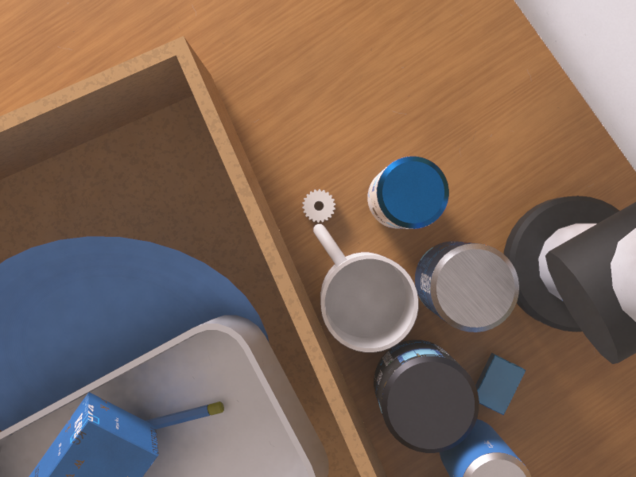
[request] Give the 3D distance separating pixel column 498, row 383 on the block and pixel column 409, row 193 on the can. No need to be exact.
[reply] 21 cm.
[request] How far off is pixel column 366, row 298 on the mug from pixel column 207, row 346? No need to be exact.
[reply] 18 cm.
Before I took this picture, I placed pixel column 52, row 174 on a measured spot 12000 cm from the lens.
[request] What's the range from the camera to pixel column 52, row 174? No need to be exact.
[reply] I think there's been a mix-up: it looks like 82 cm, not 12000 cm.
